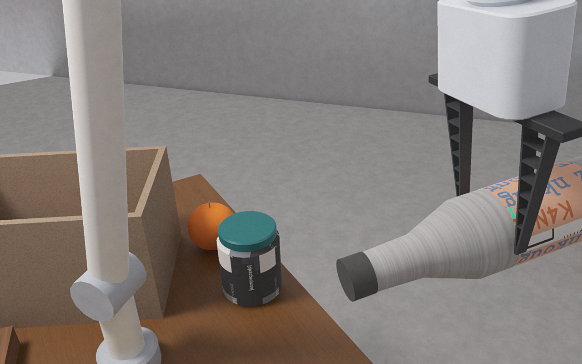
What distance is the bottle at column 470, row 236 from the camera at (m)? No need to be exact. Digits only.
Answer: 0.34
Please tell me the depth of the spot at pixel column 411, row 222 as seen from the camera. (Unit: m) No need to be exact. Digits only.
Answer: 2.44
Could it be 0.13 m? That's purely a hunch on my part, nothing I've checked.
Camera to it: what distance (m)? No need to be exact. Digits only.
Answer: 2.44
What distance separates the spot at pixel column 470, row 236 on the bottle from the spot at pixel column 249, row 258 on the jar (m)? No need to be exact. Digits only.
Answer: 0.38
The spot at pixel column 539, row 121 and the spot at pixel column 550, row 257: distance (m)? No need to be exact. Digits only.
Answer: 2.17
